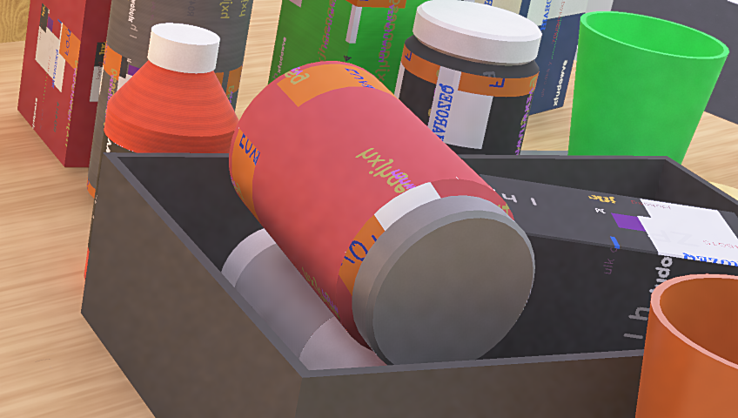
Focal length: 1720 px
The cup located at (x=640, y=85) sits 98cm from the camera.
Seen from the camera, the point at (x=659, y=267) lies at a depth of 72cm.
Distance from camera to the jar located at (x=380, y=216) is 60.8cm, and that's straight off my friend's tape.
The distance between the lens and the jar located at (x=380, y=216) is 60.8cm.
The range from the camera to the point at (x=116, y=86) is 83.4cm.
